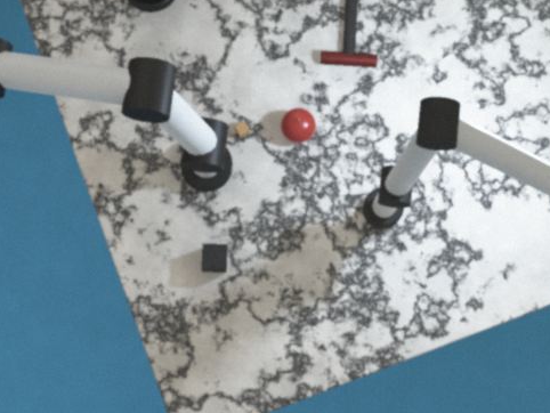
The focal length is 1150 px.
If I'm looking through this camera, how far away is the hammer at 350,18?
about 2.28 m
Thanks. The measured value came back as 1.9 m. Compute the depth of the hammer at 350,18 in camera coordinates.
1.9 m
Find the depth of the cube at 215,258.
about 1.79 m
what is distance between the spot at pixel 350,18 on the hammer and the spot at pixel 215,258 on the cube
about 0.46 m
